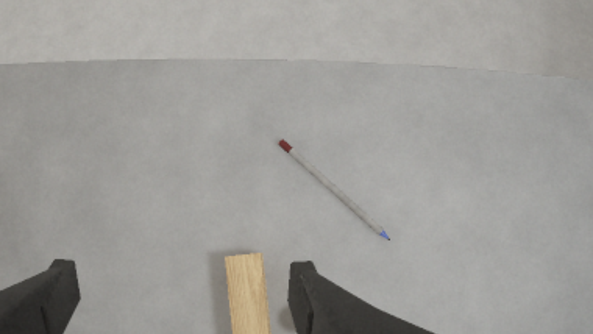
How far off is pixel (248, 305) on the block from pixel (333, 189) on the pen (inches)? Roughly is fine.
5

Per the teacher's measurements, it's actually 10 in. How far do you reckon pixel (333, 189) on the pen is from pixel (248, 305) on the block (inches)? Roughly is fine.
10

